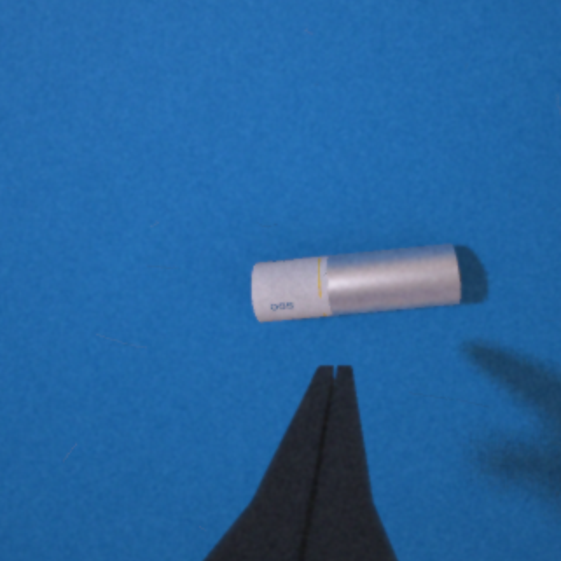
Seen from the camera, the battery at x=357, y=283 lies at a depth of 0.17 meters.
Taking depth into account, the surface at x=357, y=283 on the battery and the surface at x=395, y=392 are 0.06 meters apart.
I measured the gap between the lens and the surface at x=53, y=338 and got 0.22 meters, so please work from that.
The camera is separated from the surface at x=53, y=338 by 0.22 meters.
